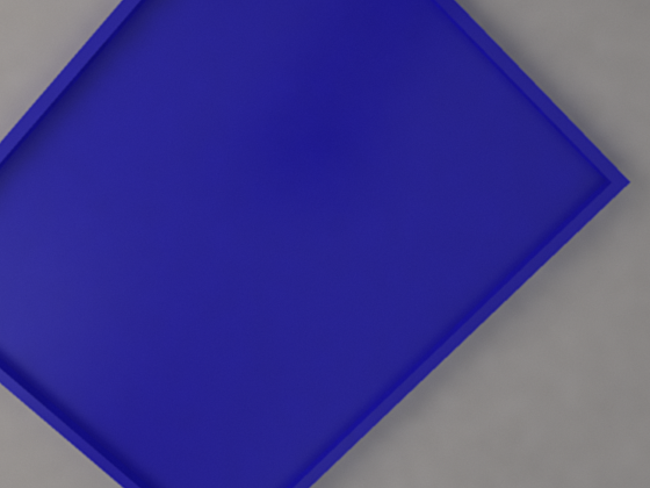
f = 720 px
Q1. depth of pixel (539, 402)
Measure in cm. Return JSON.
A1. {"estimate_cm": 37.8}

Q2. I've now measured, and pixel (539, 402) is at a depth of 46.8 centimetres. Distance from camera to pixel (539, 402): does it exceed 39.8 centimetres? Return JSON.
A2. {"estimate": true}

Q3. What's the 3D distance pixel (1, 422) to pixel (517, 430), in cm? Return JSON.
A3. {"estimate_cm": 33.7}

